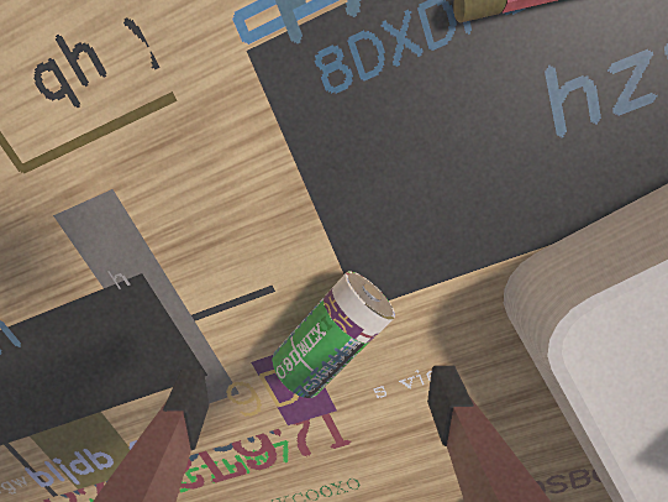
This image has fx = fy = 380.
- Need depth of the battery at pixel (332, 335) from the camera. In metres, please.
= 0.146
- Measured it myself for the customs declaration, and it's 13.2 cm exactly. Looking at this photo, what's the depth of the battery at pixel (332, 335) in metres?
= 0.132
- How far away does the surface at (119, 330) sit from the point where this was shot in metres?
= 0.157
